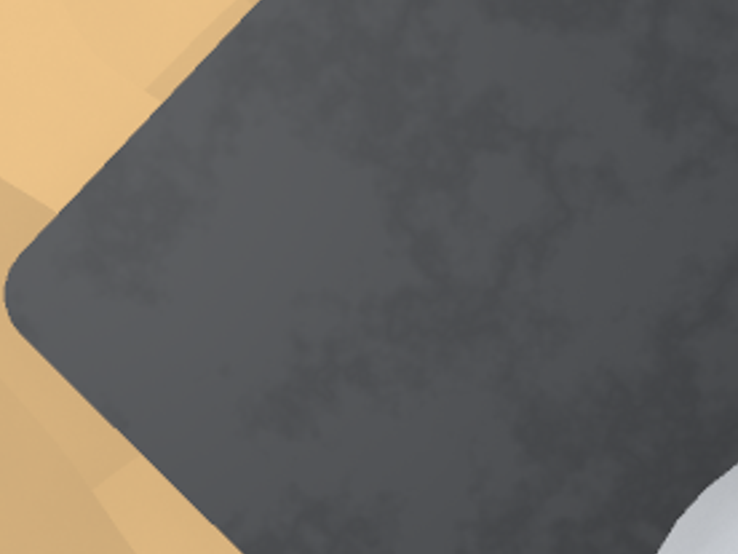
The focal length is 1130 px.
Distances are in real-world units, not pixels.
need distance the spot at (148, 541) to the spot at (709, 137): 12.6 cm.
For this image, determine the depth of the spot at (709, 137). 19.7 cm.
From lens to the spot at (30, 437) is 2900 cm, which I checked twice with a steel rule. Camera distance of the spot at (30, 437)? It looks closer to 21.4 cm, so I'd double-check that 2900 cm.
